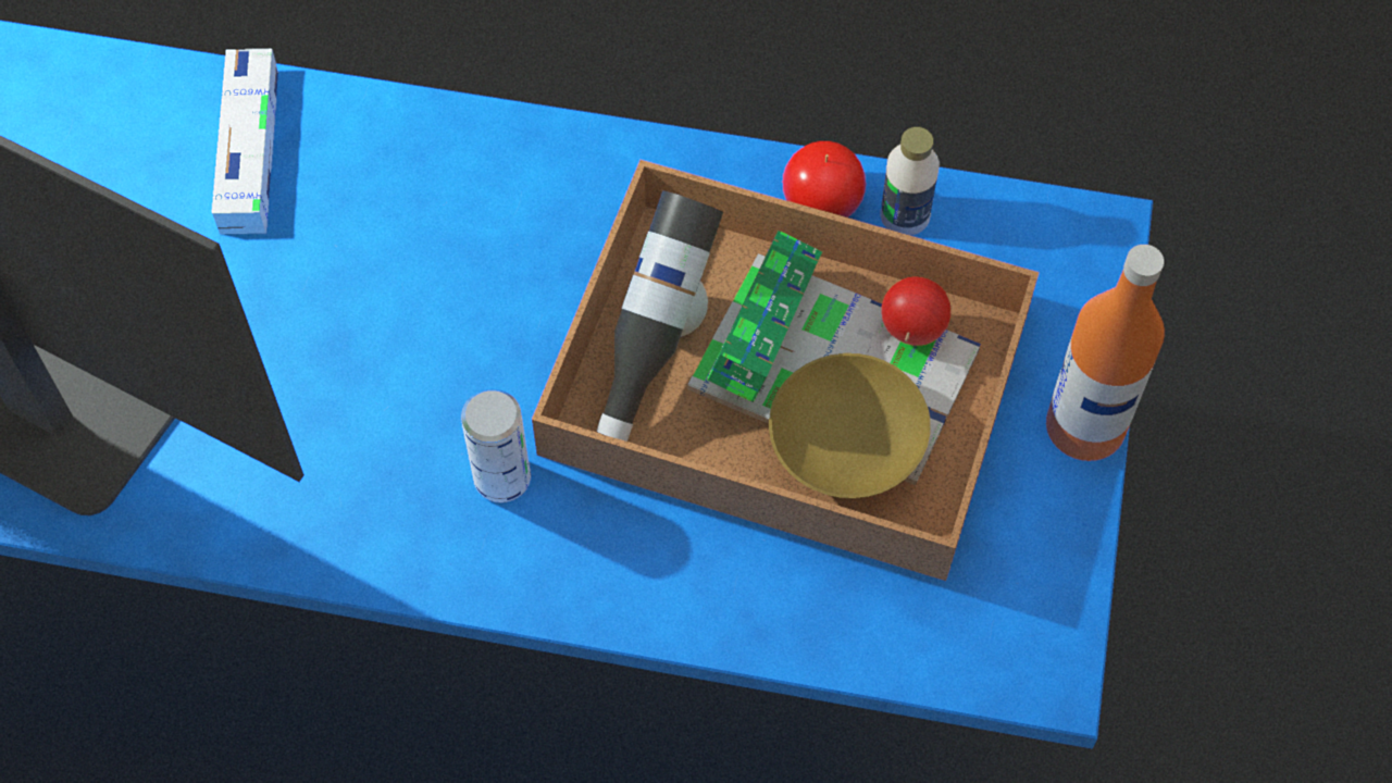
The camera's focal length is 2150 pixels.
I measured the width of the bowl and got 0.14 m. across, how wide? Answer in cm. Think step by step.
Actual span ~ 14.0 cm (your figure)
No estimate is needed, so the answer is 14.0 cm.
